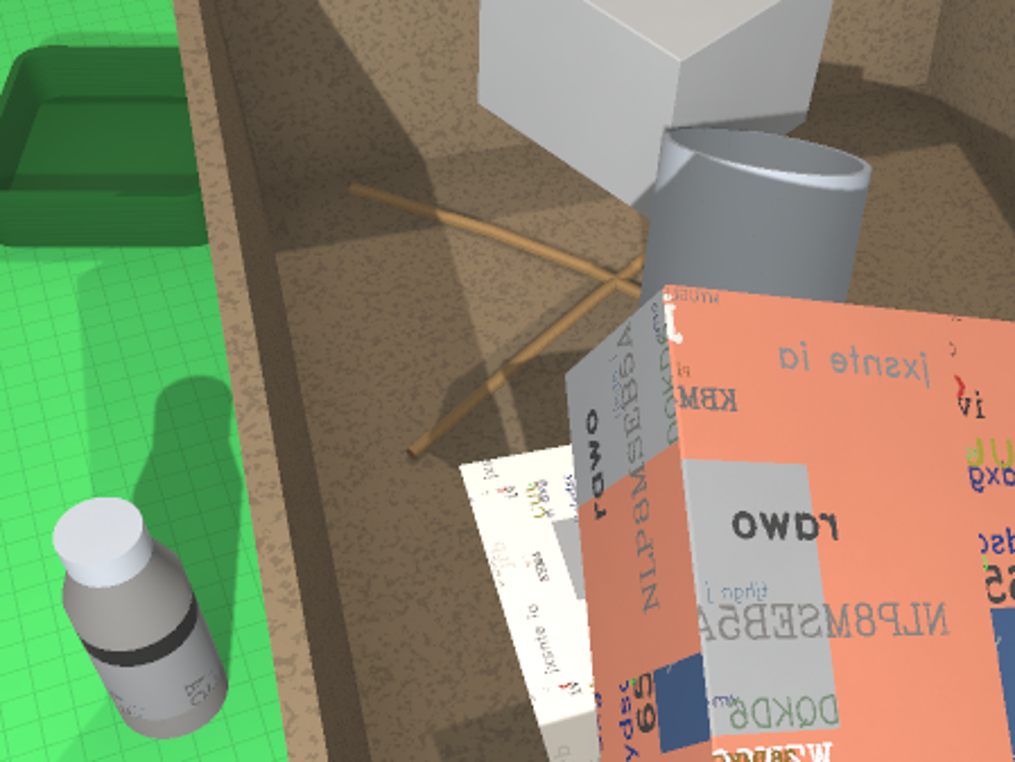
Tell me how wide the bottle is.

about 4.1 centimeters

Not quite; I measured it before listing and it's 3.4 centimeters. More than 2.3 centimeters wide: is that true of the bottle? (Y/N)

Y

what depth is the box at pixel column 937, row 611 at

about 31.1 centimeters

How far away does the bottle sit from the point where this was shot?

about 43.2 centimeters

